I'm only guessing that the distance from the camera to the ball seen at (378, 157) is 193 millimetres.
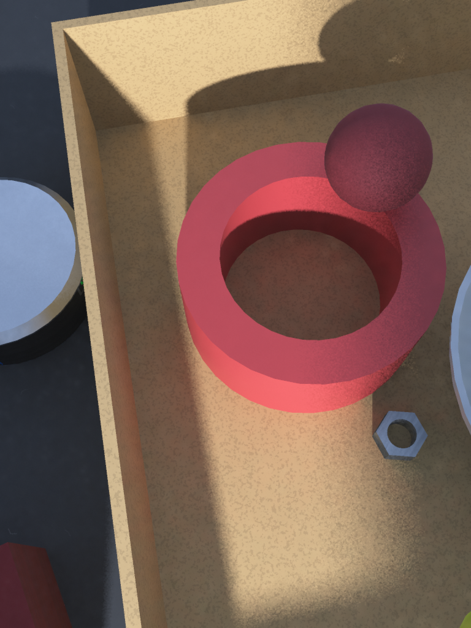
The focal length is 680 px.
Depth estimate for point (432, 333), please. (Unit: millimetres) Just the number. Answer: 319
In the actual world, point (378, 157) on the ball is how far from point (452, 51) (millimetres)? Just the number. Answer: 149
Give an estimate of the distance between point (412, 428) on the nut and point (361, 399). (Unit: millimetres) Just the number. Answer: 26
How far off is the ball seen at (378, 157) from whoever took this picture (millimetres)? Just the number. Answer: 253
